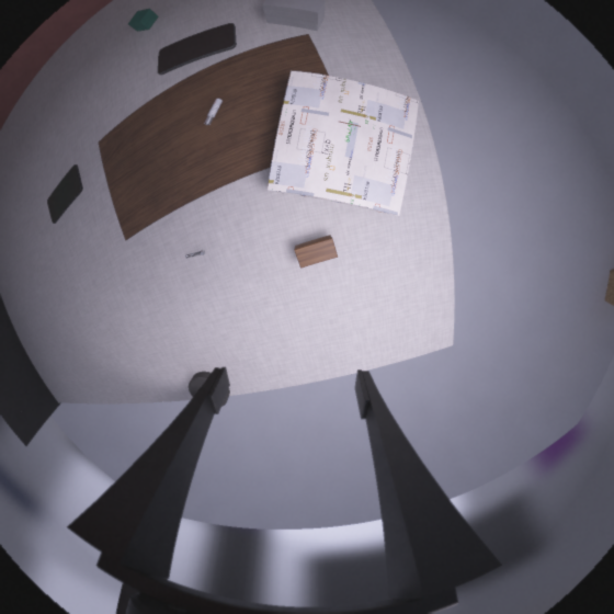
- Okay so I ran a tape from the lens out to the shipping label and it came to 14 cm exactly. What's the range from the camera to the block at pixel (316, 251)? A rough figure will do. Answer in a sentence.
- The camera is separated from the block at pixel (316, 251) by 32 cm.
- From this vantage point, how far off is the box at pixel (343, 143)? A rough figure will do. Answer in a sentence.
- The box at pixel (343, 143) has a depth from the camera of 24 cm.
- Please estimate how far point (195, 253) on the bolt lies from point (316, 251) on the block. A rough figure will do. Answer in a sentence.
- Measured point to point, point (195, 253) on the bolt and point (316, 251) on the block are 19 cm apart.
